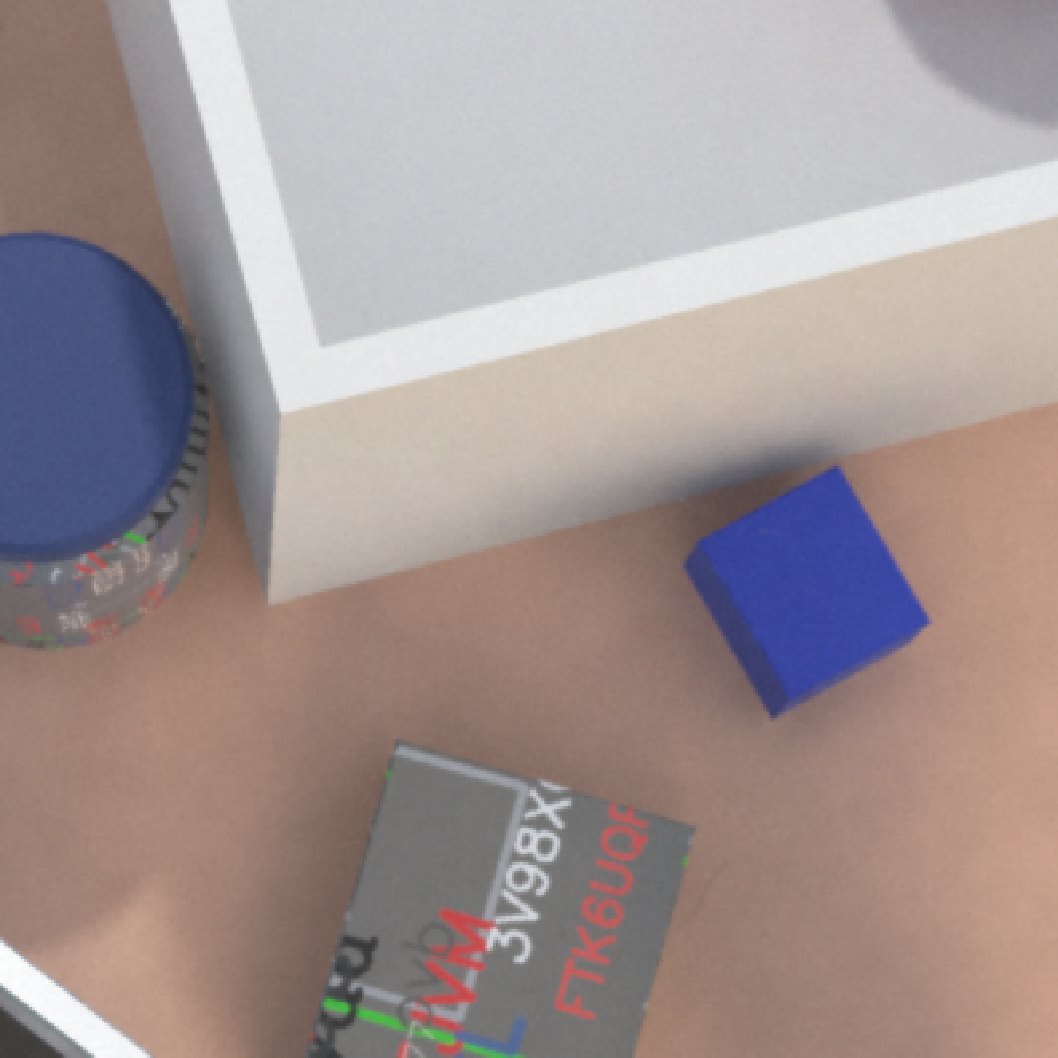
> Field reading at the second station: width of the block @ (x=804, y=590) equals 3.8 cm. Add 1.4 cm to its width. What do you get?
5.2 cm
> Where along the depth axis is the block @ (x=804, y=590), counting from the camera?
90.5 cm
